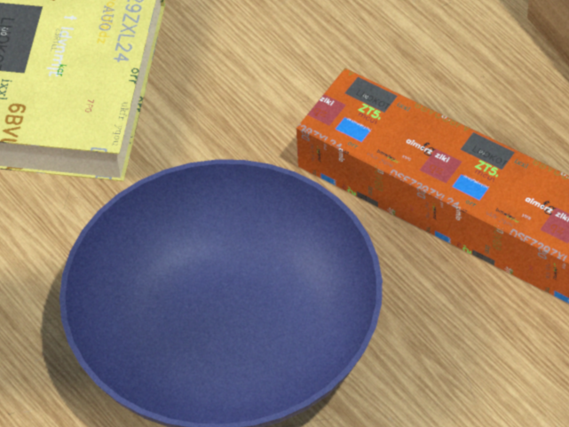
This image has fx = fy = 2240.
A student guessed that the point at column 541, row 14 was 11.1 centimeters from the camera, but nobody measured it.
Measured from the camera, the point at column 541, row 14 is 128 centimeters away.
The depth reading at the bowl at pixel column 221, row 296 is 119.1 centimeters.
